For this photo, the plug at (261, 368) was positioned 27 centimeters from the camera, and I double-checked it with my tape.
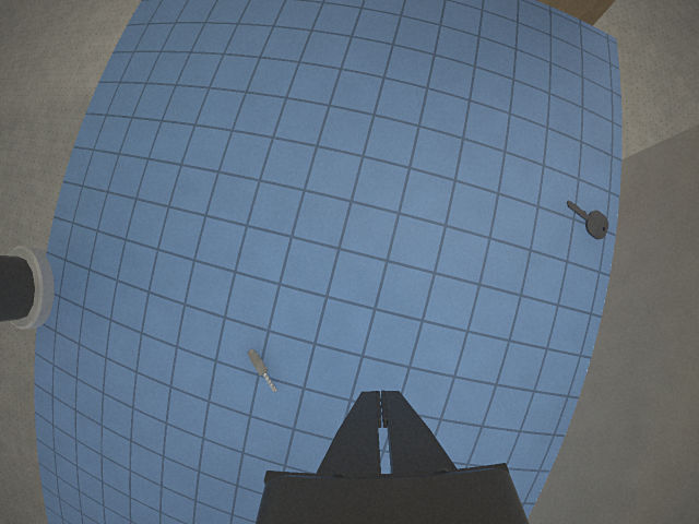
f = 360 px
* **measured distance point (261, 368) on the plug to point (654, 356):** 53 centimeters
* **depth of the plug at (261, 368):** 27 centimeters
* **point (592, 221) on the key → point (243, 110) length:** 32 centimeters
